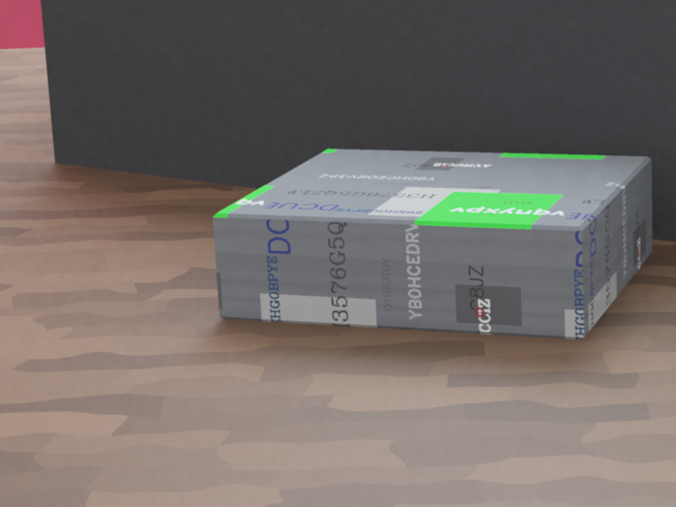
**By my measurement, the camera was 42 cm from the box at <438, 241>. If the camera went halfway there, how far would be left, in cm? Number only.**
21

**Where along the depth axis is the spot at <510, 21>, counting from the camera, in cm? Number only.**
51

